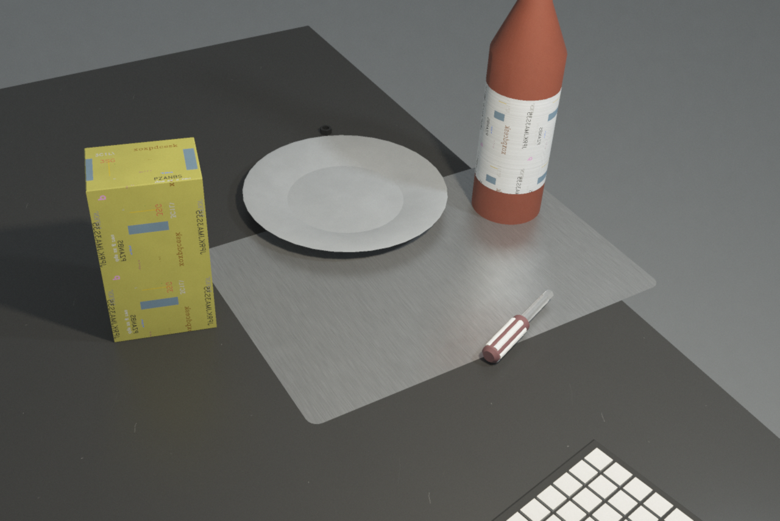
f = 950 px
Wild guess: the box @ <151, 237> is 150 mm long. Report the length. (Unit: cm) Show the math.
Distance ≈ 82.6 cm
Edges: (139, 143), (159, 335)
Size in the image = √((159 - 139)² + (335 - 143)²) = 193 px
Actual size = distance · size in the image / focal length = 82.6 · 193 / 950 = 16.8 cm
